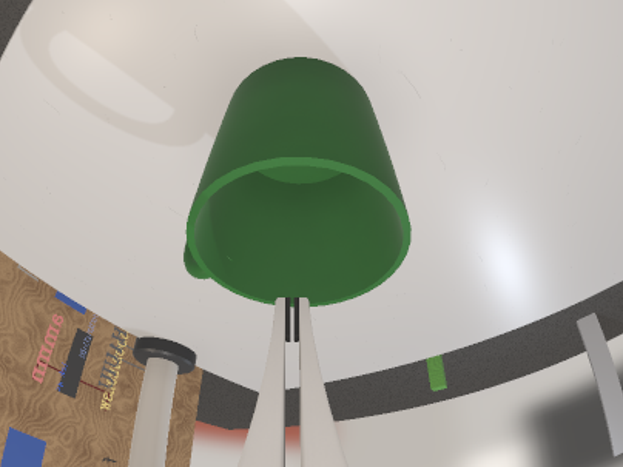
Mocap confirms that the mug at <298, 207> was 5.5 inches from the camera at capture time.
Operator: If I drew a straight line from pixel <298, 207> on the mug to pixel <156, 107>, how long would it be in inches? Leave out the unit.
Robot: 2.8
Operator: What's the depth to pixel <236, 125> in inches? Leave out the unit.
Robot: 3.4
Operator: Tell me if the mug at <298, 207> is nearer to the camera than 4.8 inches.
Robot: No.
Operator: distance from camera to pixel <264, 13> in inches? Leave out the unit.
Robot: 3.8
